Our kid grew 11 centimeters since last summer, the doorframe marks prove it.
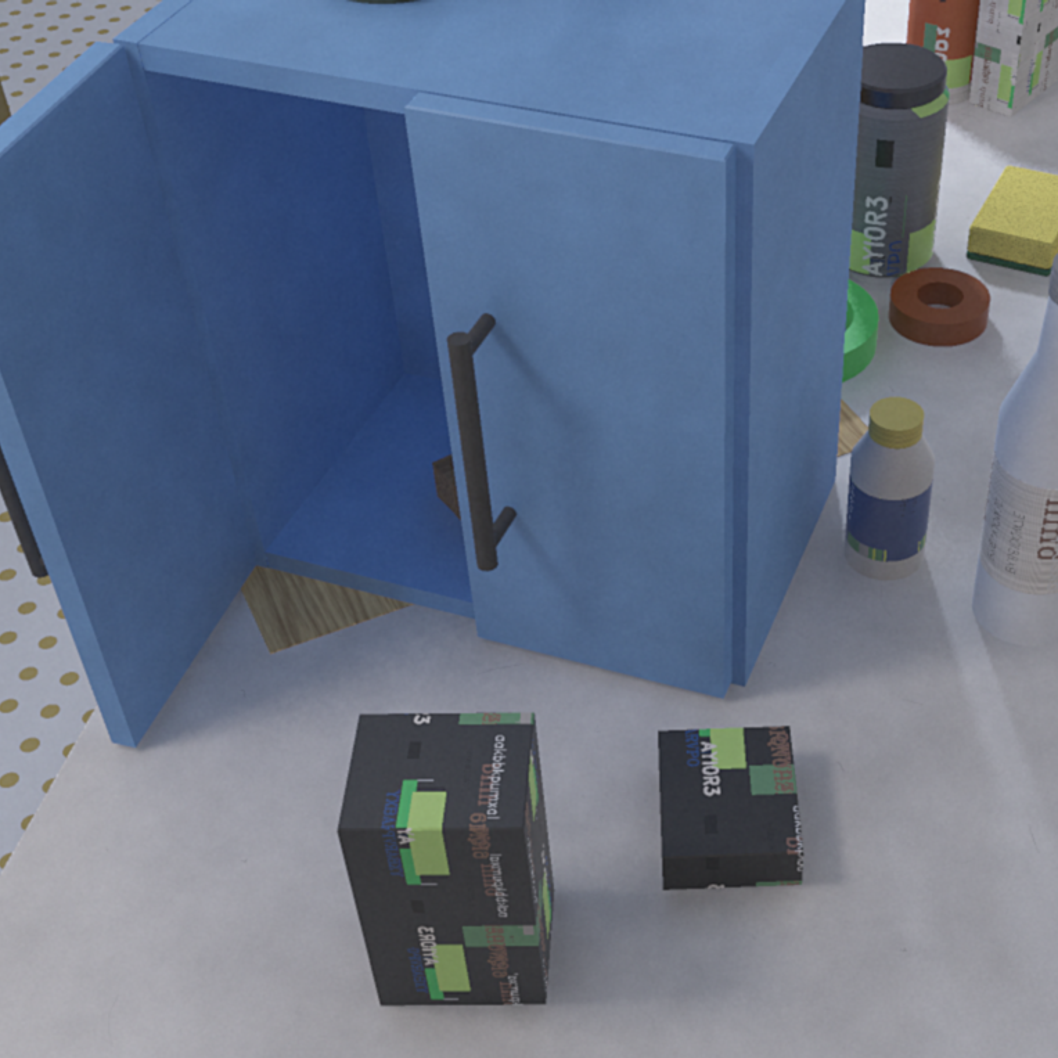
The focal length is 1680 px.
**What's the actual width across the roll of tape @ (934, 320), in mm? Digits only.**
67

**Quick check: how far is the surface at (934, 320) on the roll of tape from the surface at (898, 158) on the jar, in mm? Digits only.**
112

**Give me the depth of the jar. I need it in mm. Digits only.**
1132

